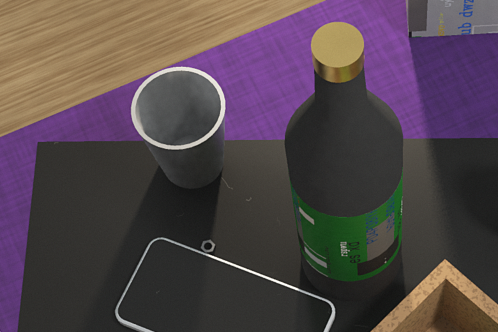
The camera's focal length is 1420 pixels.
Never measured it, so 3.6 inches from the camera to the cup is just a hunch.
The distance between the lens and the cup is 43.2 inches.
